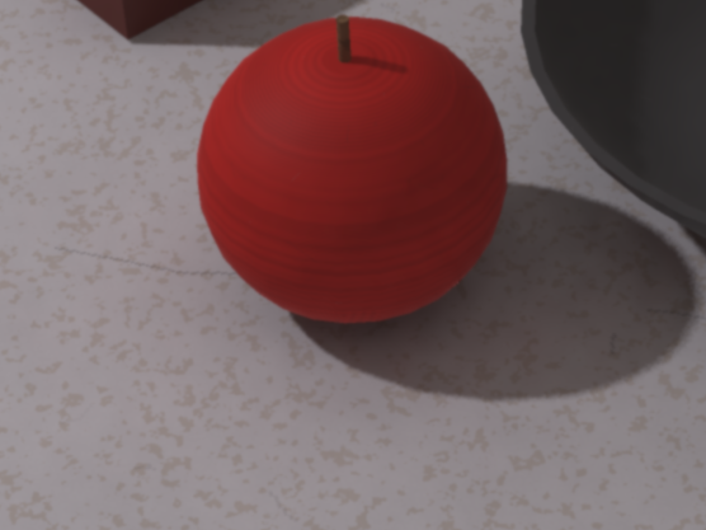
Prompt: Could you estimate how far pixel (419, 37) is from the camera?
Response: About 52.3 cm from the camera.

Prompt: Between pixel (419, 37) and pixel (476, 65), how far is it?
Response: Estimated: 7.9 cm.

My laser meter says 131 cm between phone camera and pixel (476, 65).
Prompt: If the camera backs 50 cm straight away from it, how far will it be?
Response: That would be 181 cm.

